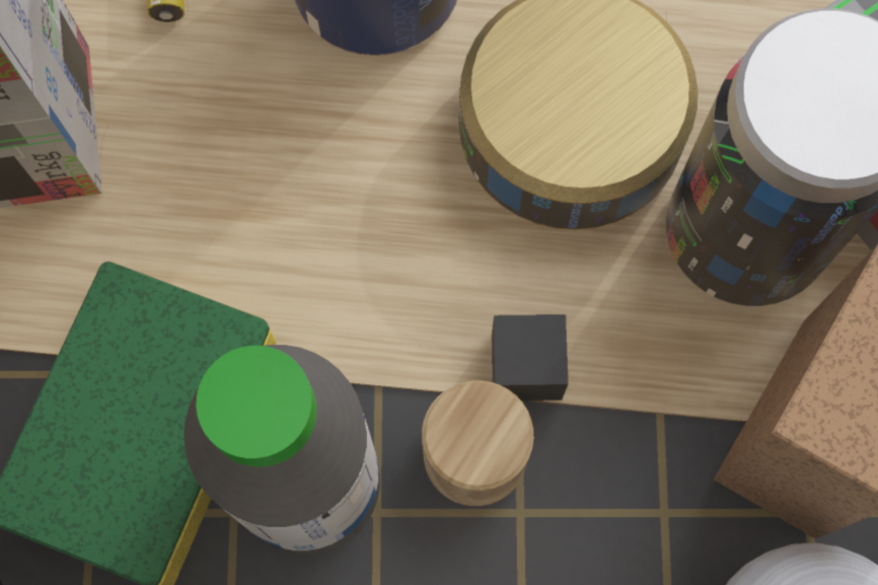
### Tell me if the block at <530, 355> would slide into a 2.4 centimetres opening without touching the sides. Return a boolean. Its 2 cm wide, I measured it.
True

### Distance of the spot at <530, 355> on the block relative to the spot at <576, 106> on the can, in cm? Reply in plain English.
Straight-line distance, the spot at <576, 106> on the can to the spot at <530, 355> on the block: 7 centimetres.

